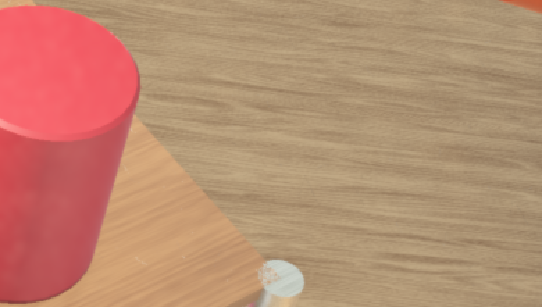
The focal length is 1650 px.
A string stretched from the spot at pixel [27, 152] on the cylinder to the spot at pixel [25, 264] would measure 2 inches.
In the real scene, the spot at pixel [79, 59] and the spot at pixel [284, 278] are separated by 4.6 inches, point to point.
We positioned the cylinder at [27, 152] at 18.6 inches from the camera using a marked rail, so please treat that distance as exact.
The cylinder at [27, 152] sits 18.6 inches from the camera.
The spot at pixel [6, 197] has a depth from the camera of 19.2 inches.
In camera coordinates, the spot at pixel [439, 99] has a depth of 101.4 inches.
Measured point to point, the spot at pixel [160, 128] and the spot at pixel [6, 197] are 74.4 inches apart.
